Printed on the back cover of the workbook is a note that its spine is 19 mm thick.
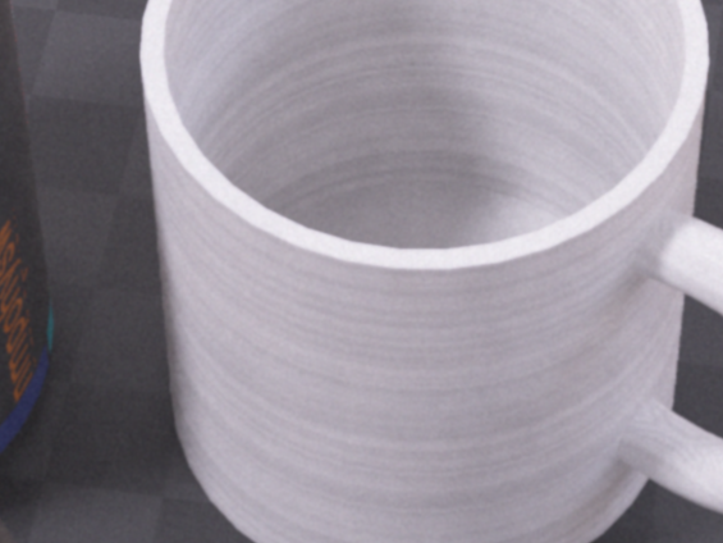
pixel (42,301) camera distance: 539 mm
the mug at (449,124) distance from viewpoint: 560 mm
